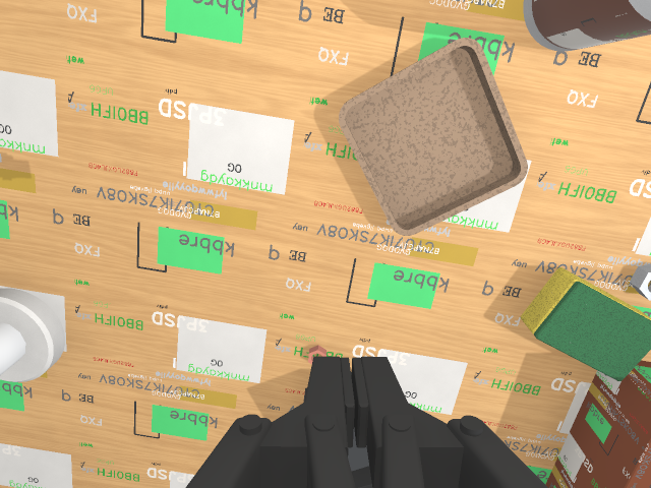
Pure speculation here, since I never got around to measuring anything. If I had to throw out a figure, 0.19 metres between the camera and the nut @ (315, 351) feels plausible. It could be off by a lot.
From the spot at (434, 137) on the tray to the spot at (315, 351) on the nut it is 0.211 metres.
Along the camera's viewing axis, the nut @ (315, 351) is 0.392 metres out.
